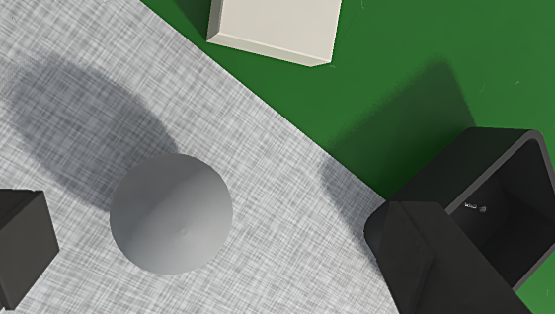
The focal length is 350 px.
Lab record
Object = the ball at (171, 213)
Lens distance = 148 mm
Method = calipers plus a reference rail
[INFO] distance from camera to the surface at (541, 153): 273 mm
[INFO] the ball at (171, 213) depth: 148 mm
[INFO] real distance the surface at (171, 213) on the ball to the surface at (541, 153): 271 mm
